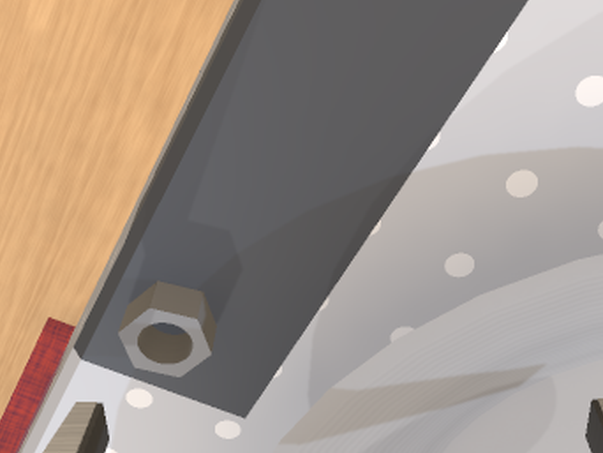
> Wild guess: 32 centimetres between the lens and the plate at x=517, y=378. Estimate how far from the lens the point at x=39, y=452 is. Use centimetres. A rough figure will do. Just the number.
15
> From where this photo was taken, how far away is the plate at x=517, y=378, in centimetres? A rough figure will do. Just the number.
13
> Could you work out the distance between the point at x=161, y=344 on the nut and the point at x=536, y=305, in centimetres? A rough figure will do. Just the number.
6
